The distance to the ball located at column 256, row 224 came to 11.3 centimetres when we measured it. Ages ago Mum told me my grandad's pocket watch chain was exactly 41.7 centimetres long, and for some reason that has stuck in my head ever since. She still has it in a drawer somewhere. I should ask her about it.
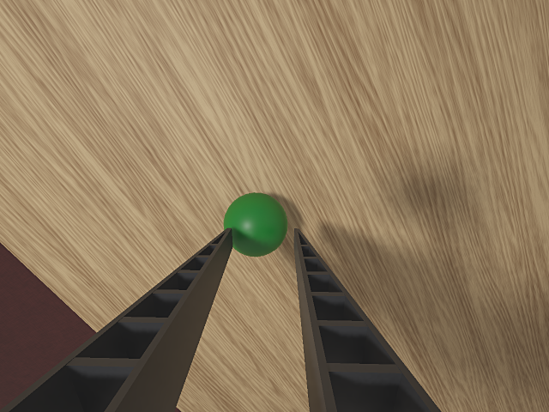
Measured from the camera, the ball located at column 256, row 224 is 11.3 centimetres away.
